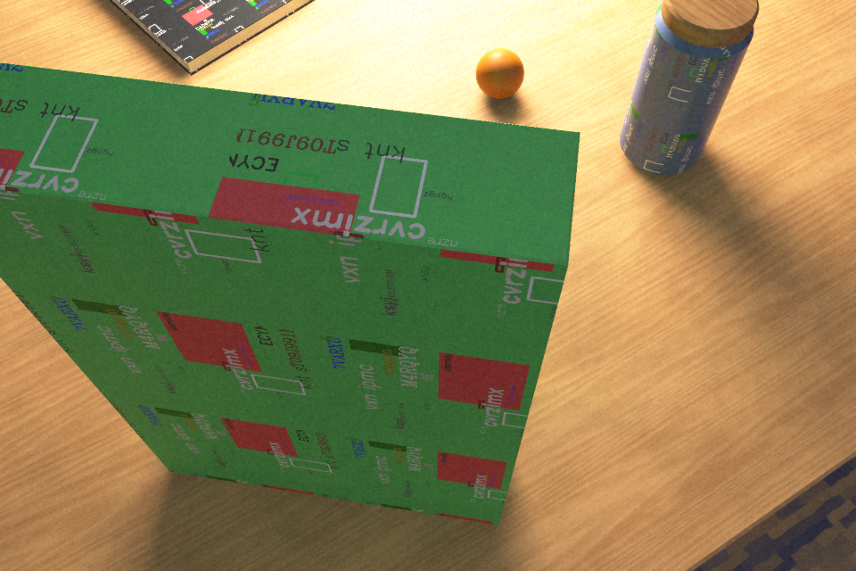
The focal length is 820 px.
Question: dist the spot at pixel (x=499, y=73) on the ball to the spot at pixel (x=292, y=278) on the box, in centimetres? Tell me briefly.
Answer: Somewhere around 42 centimeters.

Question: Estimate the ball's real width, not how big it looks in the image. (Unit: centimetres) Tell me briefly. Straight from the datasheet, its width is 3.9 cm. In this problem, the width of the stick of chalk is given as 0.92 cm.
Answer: 3.9 centimeters

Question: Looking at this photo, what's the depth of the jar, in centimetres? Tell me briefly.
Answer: 55.3 centimeters.

